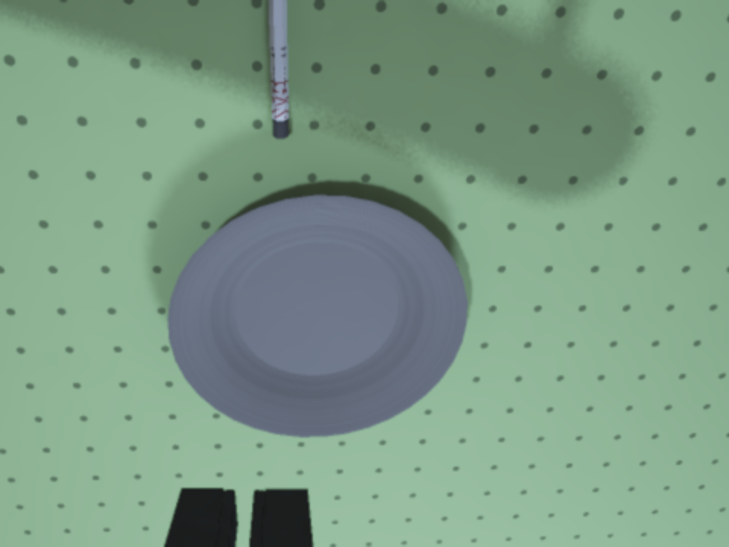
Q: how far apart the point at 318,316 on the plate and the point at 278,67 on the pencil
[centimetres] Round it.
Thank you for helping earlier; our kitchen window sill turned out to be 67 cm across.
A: 16
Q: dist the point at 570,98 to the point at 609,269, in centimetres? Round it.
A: 12
